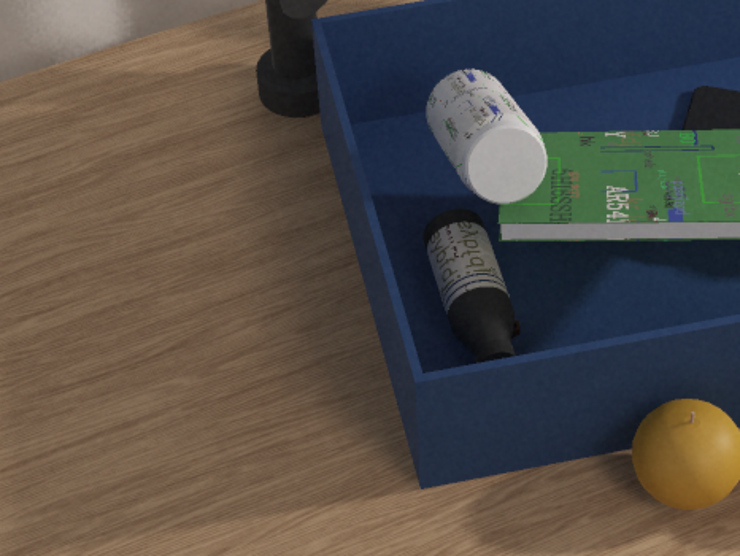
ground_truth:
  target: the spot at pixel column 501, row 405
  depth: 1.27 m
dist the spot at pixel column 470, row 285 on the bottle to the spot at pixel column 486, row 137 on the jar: 0.12 m
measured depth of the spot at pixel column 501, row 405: 1.27 m
